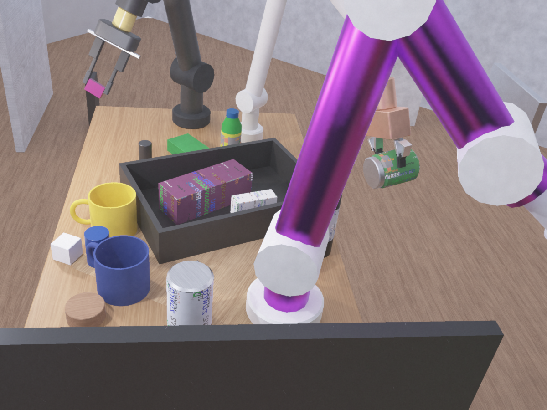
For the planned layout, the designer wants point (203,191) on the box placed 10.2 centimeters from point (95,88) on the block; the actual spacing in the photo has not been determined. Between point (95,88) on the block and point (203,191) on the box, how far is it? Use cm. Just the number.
35.3
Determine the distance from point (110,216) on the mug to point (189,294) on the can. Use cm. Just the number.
29.4
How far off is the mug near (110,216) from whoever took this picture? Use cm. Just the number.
107.3
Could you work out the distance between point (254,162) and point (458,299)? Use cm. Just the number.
149.9
